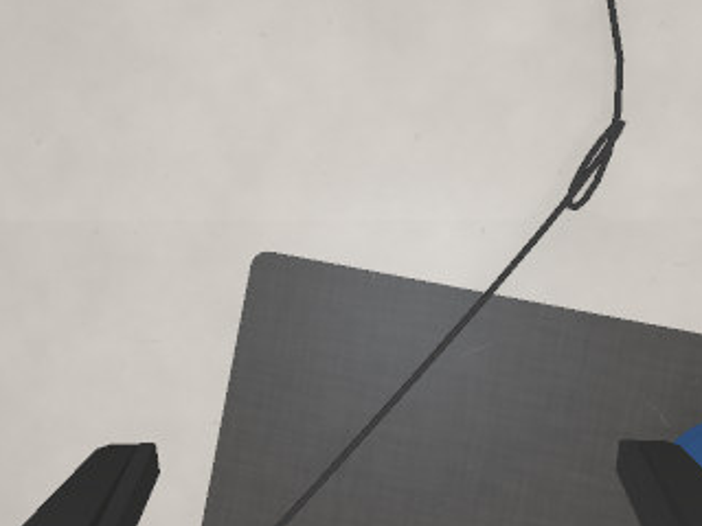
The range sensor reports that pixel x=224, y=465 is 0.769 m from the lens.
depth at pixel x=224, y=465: 0.769 m
